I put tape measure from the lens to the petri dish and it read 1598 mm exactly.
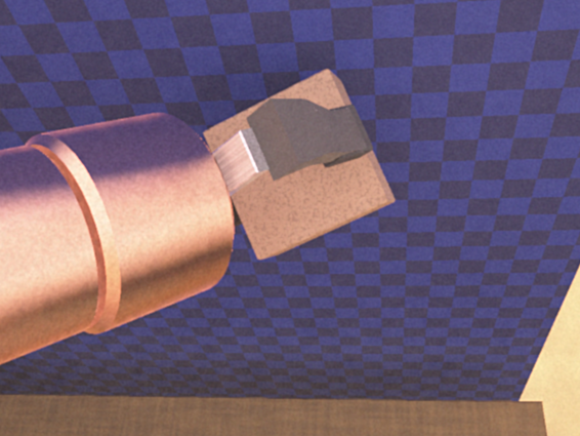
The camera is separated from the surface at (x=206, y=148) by 240 mm.
